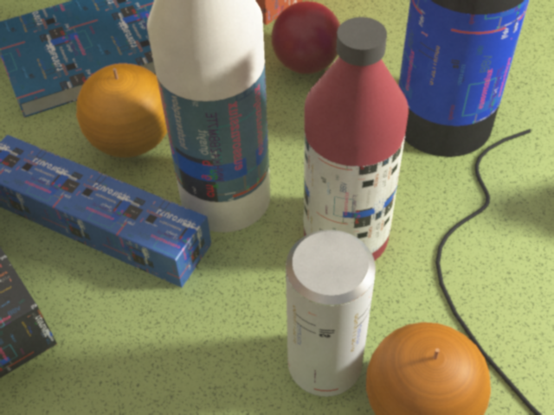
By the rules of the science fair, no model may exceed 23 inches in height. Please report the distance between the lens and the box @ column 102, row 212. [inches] 24.1 inches
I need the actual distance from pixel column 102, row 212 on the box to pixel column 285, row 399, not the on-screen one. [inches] 7.9 inches
